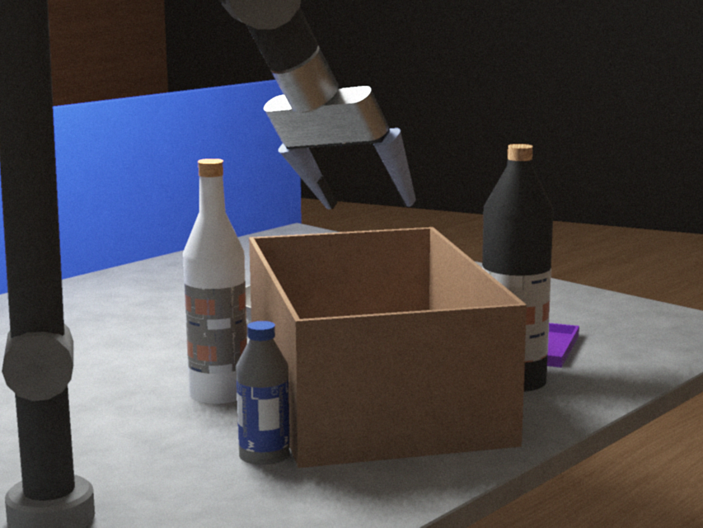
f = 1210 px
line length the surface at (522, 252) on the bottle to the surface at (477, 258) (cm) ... 302.7
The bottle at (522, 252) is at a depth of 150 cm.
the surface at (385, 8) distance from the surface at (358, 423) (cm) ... 403.6
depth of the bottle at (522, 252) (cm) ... 150
